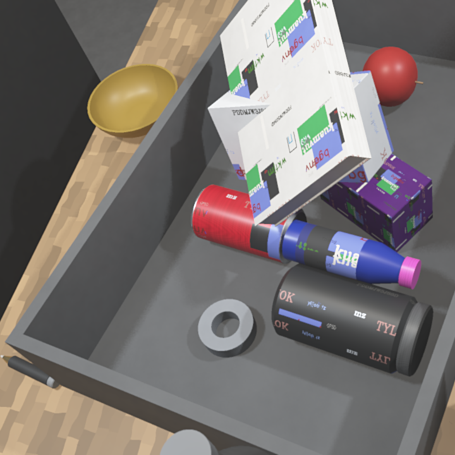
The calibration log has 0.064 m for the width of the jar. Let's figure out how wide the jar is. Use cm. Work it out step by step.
Physical size = 6.4 cm, as given
Answer: 6.4 cm
